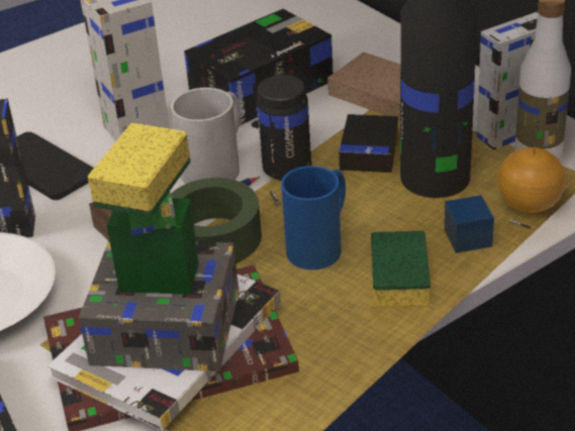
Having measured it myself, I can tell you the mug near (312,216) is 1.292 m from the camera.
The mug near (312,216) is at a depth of 1.292 m.
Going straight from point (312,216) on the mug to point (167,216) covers 0.236 m.
